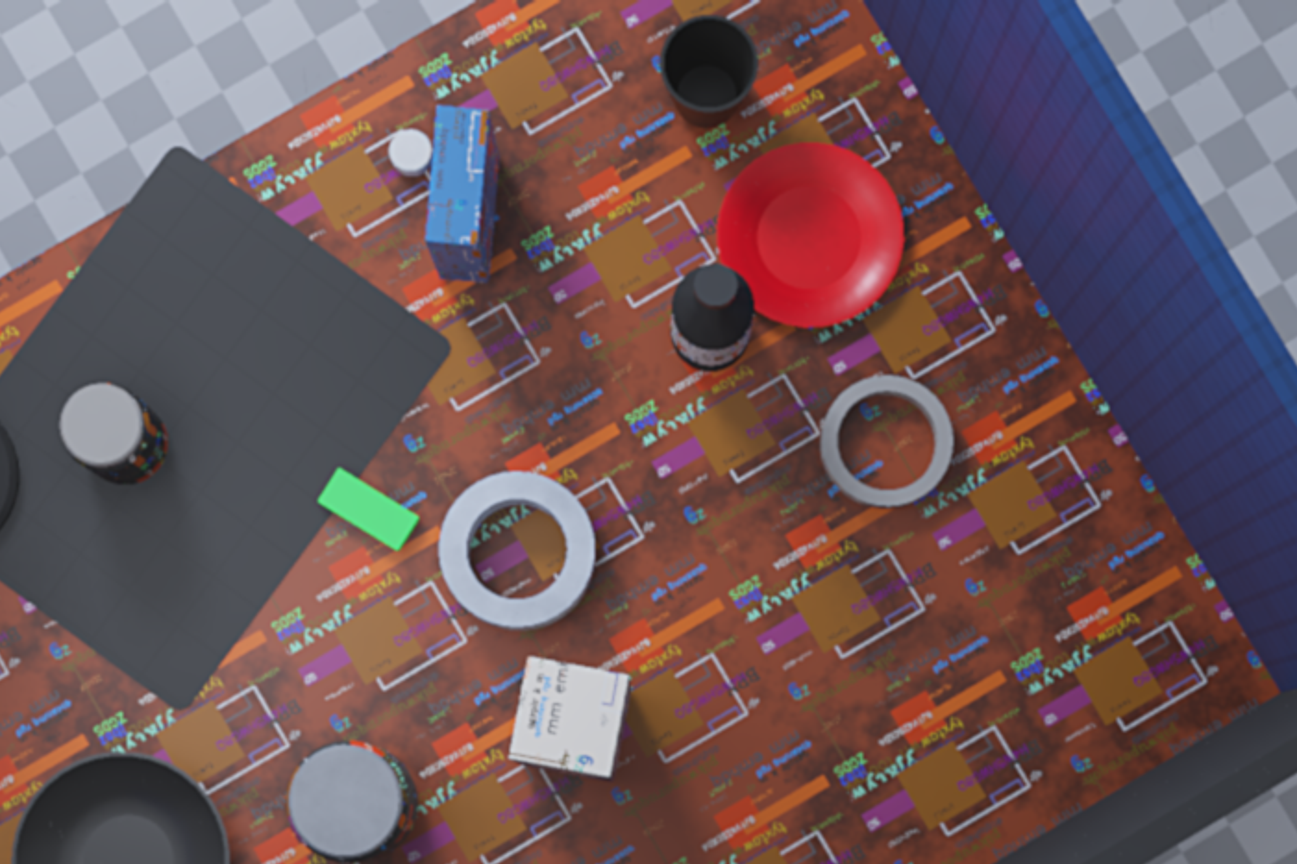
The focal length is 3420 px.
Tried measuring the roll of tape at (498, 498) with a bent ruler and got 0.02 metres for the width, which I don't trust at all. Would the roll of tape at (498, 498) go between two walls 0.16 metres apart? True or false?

True.

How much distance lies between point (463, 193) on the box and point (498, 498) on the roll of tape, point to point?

0.24 metres.

